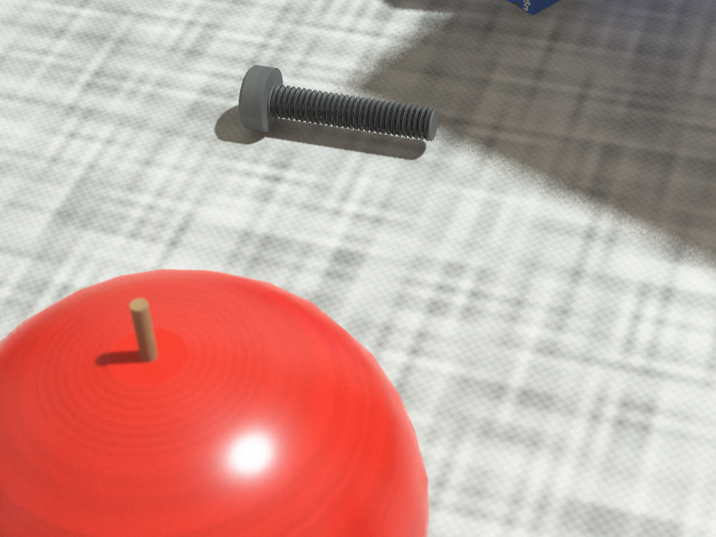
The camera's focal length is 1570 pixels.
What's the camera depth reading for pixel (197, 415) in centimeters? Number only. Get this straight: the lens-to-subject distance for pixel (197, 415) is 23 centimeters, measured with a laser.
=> 23
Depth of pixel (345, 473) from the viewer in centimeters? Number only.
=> 23.5
